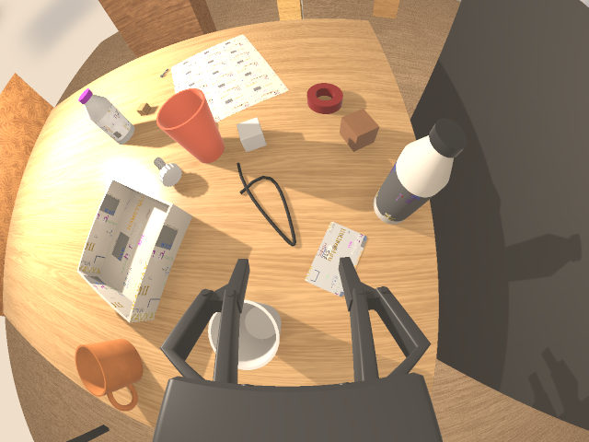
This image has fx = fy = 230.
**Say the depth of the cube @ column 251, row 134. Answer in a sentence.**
The cube @ column 251, row 134 sits about 31.6 cm away.

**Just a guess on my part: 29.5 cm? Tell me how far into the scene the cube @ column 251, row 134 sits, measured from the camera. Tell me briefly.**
Close to 31.6 cm.

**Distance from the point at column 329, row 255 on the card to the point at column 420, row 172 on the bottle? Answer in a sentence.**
It's about 15.8 cm.

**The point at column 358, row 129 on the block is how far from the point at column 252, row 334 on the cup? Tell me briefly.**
Approximately 31.1 cm.

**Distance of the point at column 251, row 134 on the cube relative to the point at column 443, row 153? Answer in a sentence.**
It comes to 25.5 cm.

